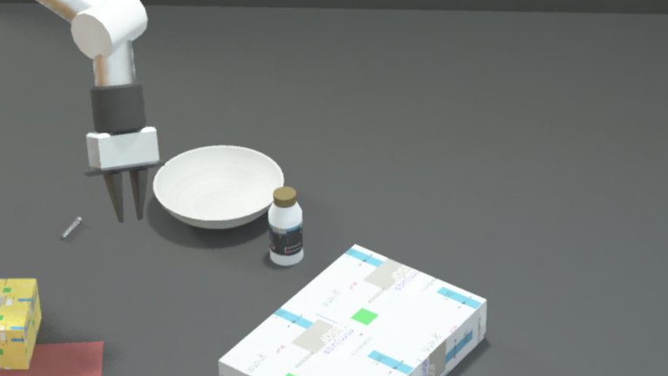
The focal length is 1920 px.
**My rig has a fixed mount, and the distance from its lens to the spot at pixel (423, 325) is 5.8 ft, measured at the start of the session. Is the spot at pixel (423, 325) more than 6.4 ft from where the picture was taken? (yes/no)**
no

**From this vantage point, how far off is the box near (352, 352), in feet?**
The camera is 5.7 ft from the box near (352, 352).

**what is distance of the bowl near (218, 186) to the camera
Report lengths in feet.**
6.7 ft from the camera.

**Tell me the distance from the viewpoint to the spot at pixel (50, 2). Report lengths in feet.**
5.6 ft.

